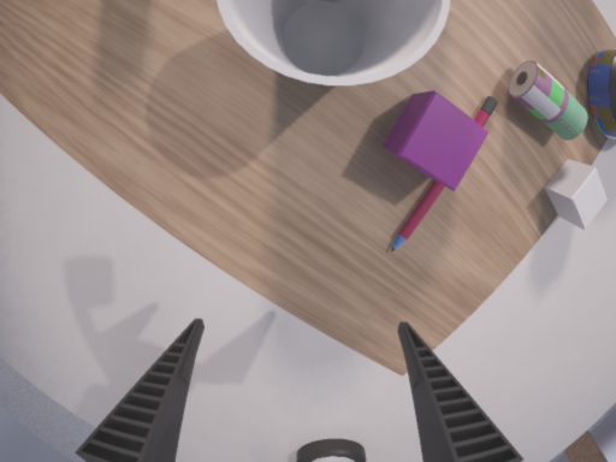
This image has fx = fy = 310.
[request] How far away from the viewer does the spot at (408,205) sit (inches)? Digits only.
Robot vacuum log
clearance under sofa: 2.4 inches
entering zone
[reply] 8.5
